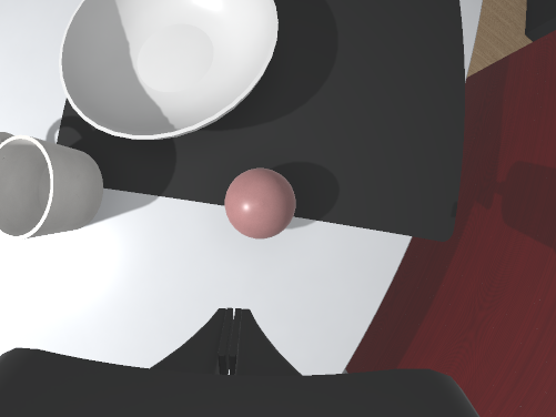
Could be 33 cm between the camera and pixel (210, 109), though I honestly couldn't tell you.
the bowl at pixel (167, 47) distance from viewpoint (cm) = 27
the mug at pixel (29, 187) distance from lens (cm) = 25
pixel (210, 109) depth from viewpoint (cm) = 26
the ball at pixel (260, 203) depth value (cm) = 23
